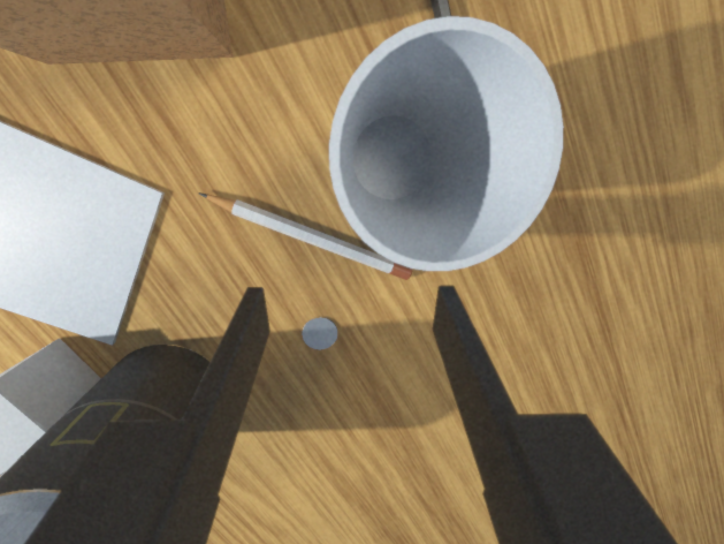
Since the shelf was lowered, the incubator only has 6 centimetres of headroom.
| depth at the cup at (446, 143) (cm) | 17 |
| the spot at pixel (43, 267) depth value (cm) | 19 |
